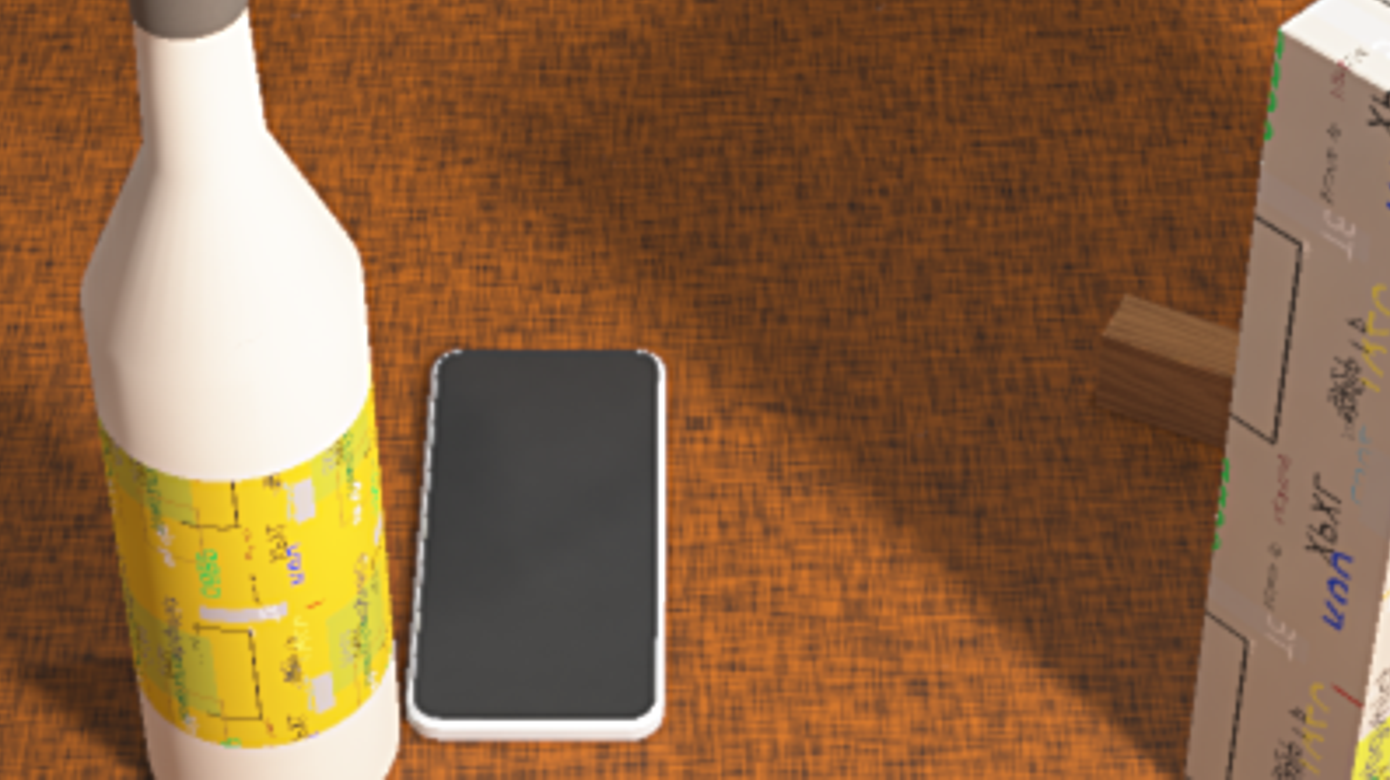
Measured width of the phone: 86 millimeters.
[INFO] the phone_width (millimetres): 86
